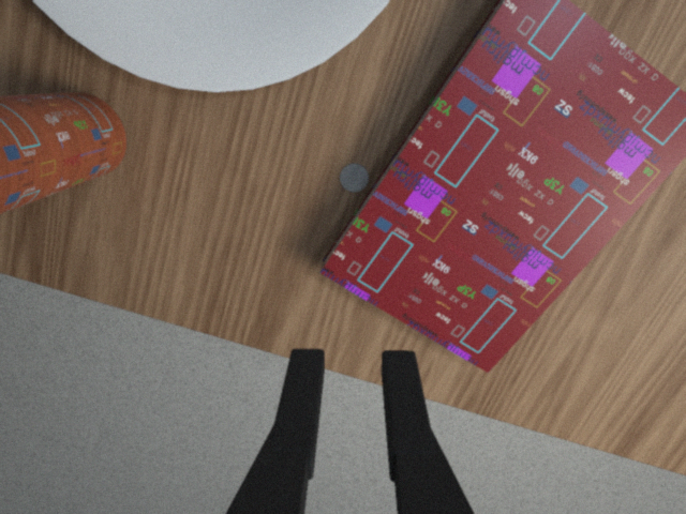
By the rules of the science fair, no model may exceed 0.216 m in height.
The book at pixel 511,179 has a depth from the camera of 0.285 m.
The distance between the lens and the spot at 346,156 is 0.306 m.
